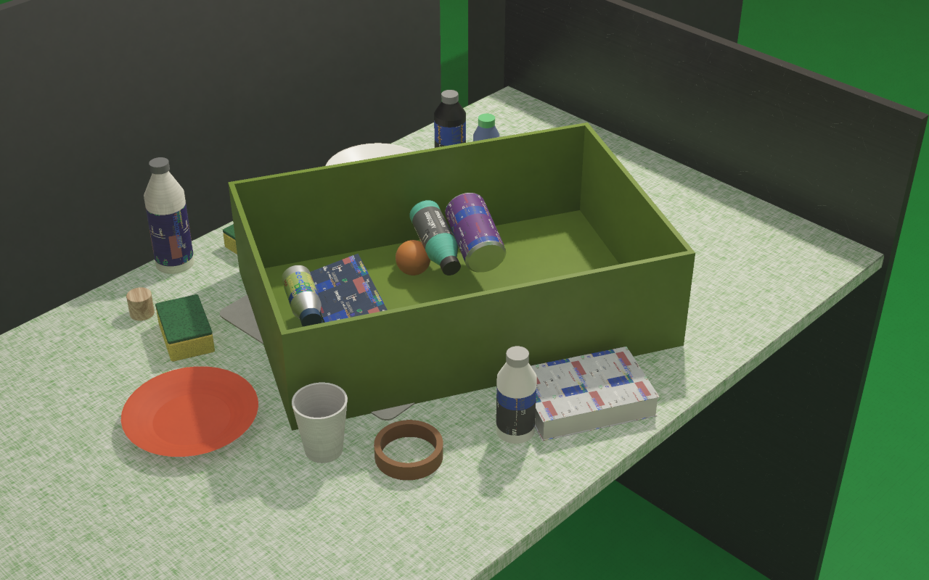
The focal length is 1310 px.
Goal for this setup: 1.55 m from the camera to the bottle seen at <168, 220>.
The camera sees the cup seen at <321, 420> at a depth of 1.71 m.
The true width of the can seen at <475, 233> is 0.06 m.
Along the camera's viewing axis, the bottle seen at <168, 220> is 2.06 m out.
